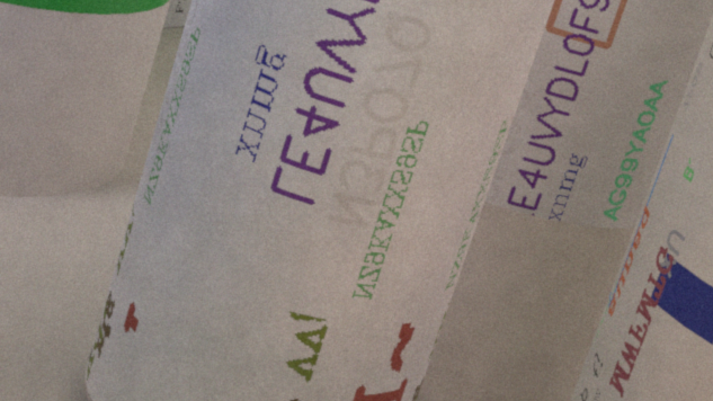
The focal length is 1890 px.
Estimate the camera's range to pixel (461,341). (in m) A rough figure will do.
0.35 meters from the camera.
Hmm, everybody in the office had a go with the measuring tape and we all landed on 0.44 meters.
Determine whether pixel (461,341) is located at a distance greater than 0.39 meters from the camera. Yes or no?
yes
